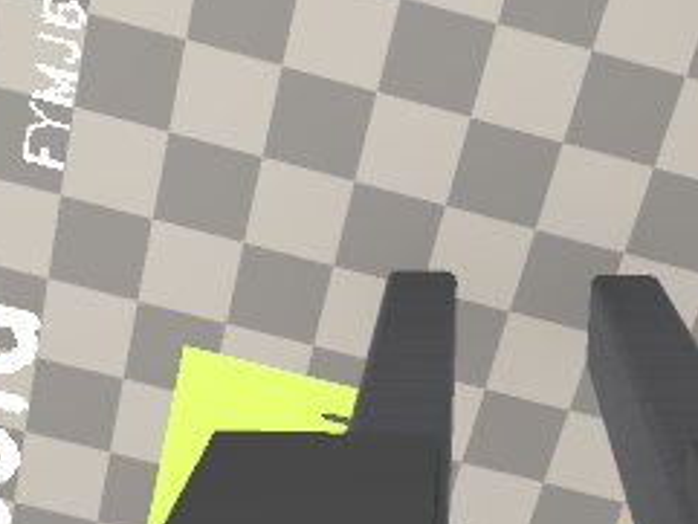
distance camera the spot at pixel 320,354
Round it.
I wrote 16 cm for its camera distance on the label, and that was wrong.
15 cm.
